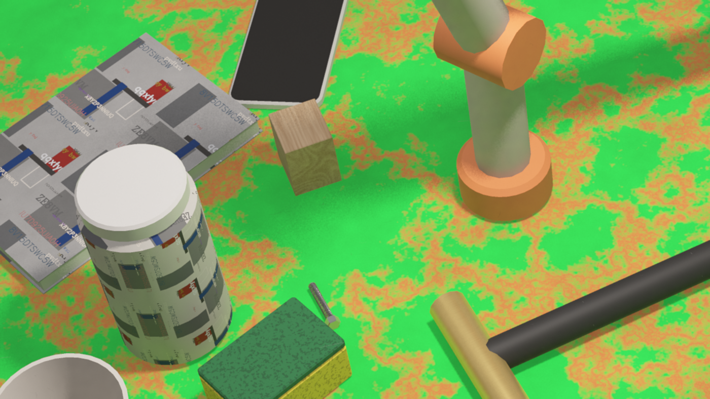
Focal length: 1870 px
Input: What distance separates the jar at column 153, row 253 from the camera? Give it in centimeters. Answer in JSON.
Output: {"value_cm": 121}
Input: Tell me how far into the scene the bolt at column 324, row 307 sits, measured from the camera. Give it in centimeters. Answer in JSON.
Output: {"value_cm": 131}
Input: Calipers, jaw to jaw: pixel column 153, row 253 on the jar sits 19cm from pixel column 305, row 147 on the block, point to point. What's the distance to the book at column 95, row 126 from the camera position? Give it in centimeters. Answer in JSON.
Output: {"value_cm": 144}
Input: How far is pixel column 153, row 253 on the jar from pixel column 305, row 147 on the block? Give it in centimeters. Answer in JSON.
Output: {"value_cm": 19}
